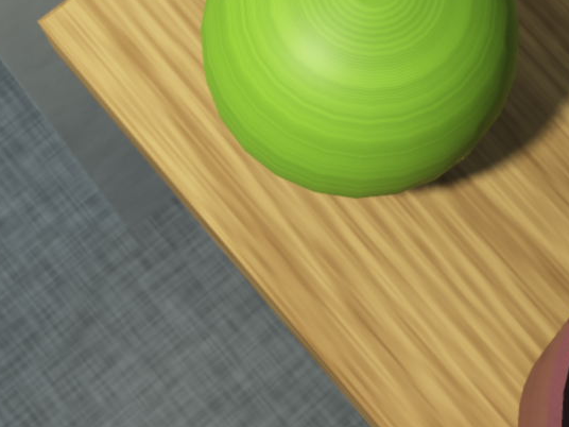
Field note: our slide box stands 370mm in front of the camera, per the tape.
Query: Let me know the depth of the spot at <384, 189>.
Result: Approximately 251mm.
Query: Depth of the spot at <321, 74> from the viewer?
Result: Approximately 226mm.
